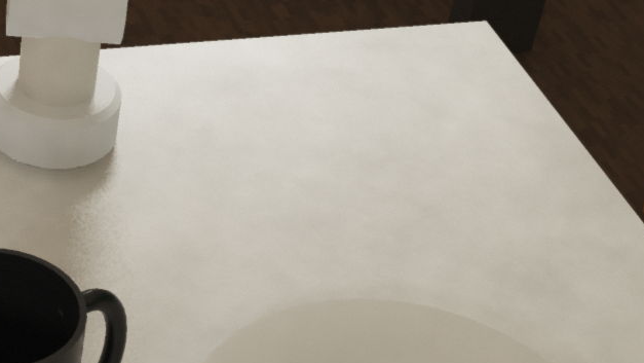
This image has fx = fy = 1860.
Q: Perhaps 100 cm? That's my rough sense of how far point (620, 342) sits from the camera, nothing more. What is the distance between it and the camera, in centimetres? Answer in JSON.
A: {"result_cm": 101}
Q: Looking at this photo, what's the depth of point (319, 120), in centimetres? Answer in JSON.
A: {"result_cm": 112.5}
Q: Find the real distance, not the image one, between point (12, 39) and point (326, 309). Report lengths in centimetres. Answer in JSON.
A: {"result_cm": 171.8}
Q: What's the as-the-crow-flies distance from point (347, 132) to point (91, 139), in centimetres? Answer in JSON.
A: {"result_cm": 16.7}
